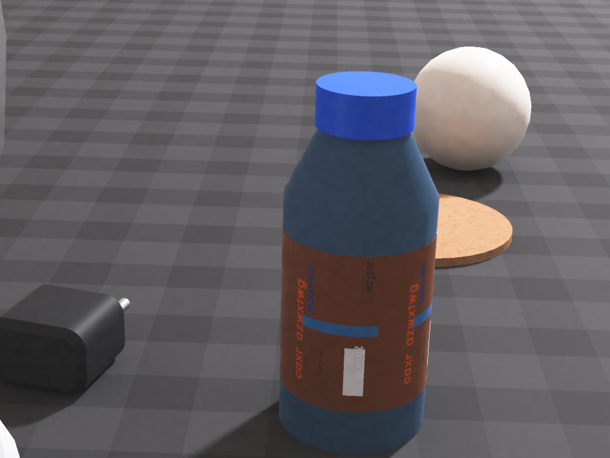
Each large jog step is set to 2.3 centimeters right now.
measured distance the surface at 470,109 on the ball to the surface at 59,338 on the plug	28 centimeters.
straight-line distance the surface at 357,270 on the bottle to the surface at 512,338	12 centimeters.
